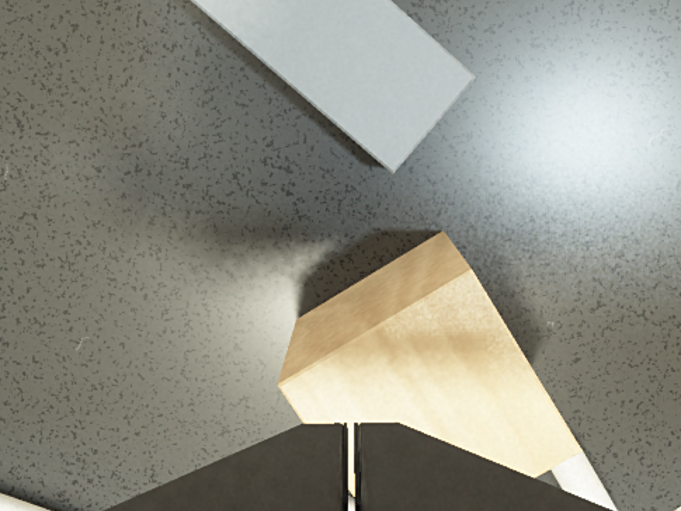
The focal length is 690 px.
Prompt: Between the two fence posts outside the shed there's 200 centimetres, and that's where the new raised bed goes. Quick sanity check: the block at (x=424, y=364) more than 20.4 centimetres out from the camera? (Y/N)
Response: N

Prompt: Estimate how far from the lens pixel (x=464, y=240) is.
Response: 18.9 centimetres

